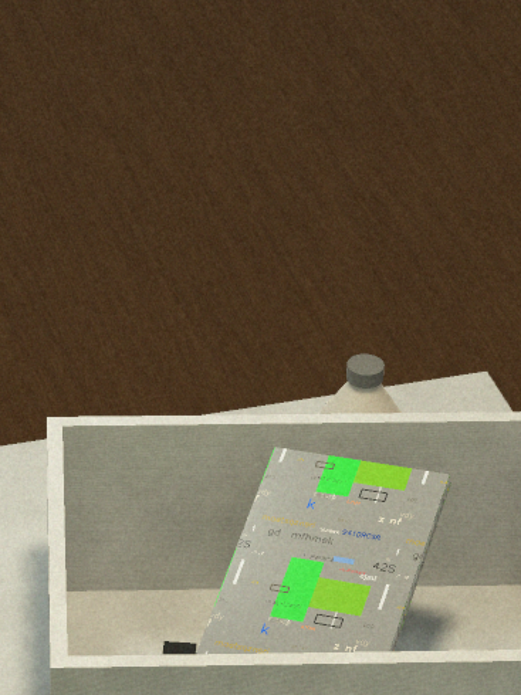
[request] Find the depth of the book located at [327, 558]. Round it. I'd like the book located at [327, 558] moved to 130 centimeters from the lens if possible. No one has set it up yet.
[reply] approx. 219 centimeters
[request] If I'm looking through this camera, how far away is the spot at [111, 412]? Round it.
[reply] approx. 416 centimeters
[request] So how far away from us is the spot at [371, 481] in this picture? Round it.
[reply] approx. 223 centimeters
